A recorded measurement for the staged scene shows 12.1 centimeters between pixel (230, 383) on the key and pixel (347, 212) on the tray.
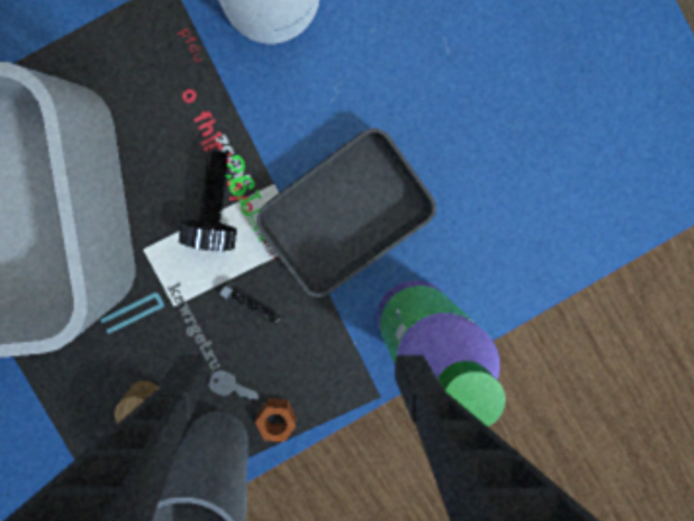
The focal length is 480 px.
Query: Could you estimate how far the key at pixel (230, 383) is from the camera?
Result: 28.3 centimeters
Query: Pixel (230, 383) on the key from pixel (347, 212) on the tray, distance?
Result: 12.1 centimeters
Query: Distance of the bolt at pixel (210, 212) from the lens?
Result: 24.3 centimeters
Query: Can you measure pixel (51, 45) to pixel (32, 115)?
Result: 3.9 centimeters
